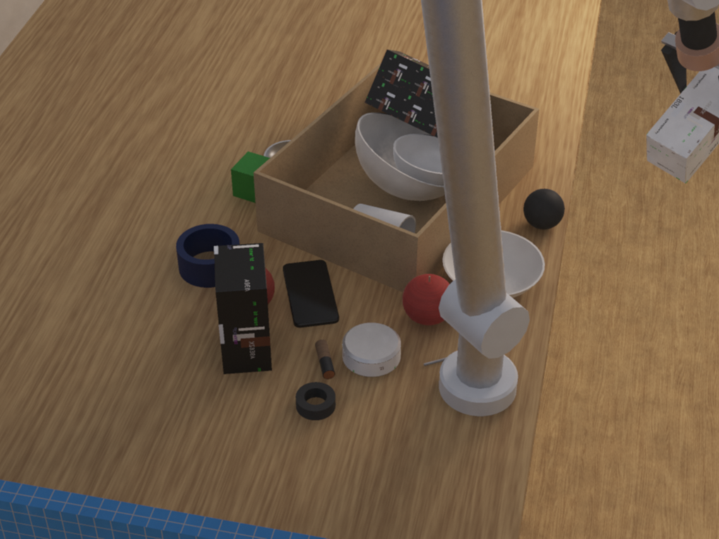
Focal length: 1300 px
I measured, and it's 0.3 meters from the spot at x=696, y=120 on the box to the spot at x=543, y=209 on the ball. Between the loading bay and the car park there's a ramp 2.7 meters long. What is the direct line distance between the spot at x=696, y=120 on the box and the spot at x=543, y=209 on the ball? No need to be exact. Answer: 0.3 meters
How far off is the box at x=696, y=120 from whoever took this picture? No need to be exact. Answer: 1.4 meters
